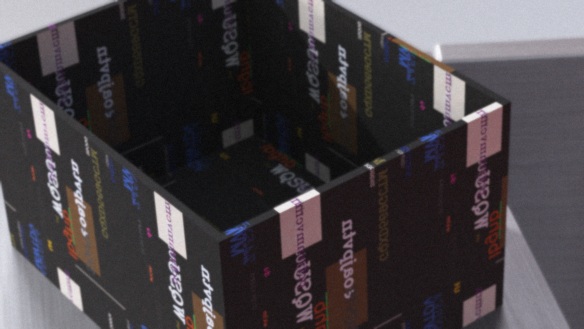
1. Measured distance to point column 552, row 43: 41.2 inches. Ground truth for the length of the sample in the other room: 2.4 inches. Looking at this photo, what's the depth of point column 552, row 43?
That's 41.2 inches.
